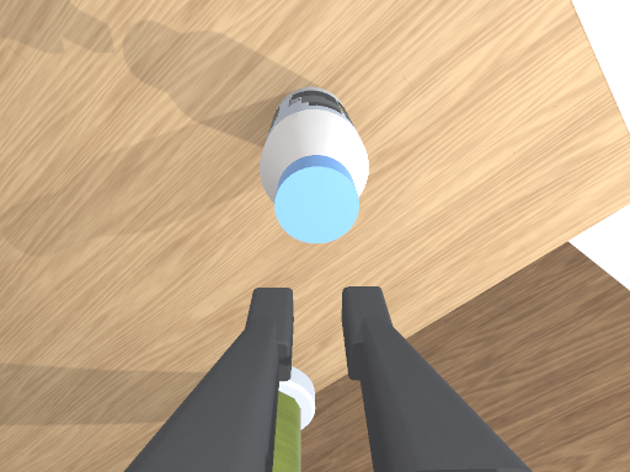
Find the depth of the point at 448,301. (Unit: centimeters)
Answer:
31.4
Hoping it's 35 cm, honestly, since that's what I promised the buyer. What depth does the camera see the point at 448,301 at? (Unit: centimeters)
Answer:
31.4
